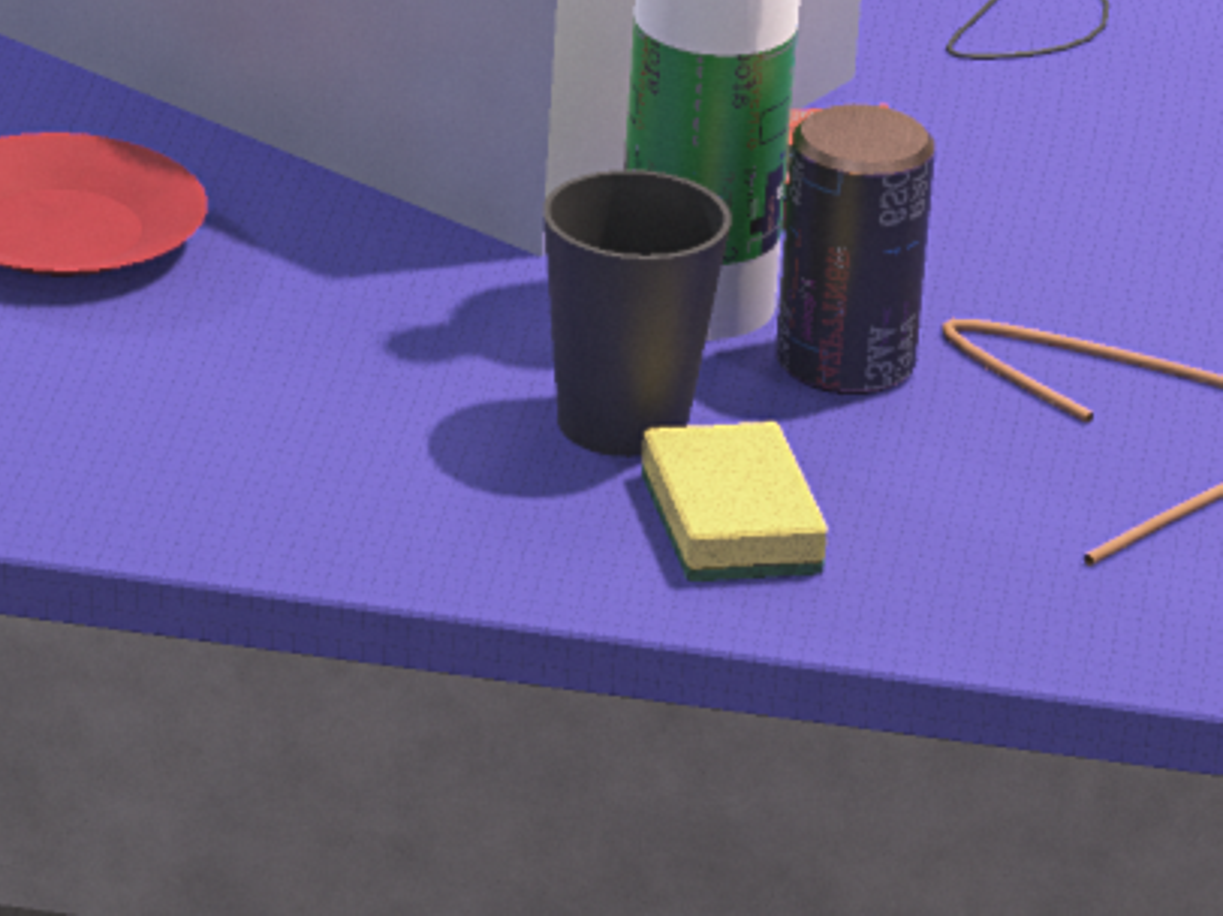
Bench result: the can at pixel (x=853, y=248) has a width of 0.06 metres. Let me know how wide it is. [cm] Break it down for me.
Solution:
Real size ≈ 6.0 cm, as given
There's nothing to calculate: the width is 6.0 cm.
